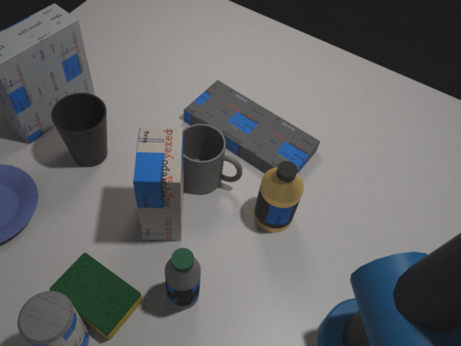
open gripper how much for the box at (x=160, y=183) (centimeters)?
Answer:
about 6.7 centimetres
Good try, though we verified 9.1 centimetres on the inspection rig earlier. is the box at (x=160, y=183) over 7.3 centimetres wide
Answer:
yes
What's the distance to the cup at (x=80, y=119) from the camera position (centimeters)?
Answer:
about 113.2 centimetres
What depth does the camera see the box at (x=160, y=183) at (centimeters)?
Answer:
about 86 centimetres
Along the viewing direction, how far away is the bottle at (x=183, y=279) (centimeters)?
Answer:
about 85.6 centimetres
